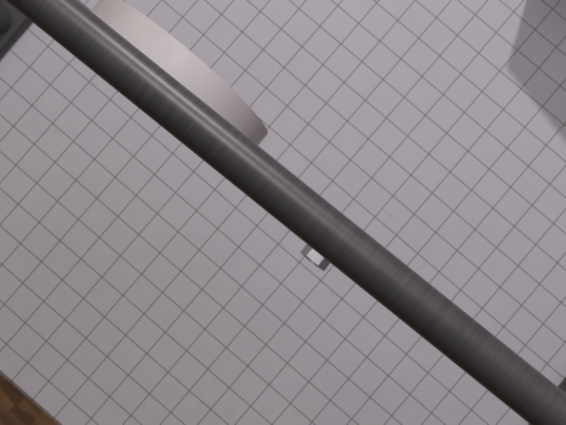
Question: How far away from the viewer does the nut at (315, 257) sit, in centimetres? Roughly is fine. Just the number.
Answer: 64

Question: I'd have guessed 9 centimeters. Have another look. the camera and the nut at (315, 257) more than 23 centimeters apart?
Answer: Yep.

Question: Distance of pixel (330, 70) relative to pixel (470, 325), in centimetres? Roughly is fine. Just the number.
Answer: 34

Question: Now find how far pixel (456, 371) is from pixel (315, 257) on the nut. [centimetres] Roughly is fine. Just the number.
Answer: 23

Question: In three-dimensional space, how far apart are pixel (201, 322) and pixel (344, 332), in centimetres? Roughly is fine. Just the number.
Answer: 9

